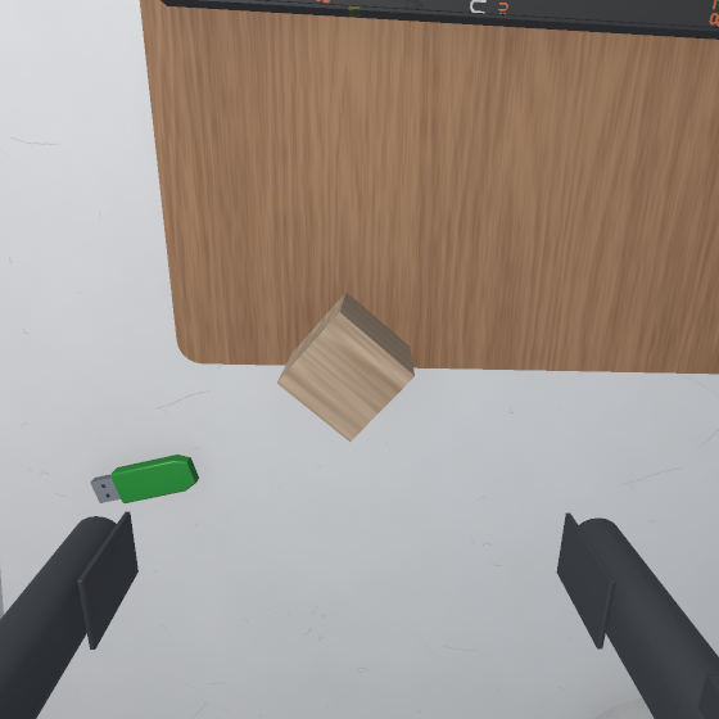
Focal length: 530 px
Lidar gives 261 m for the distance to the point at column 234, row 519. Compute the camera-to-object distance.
I think there's been a mix-up: it looks like 261 mm, not 261 m.

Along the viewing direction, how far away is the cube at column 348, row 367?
194 mm

